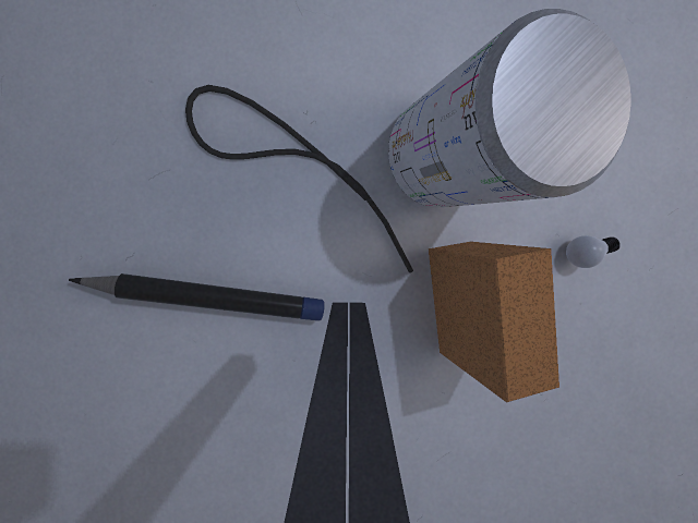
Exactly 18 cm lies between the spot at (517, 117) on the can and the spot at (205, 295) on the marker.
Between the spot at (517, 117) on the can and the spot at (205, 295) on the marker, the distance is 18 cm.
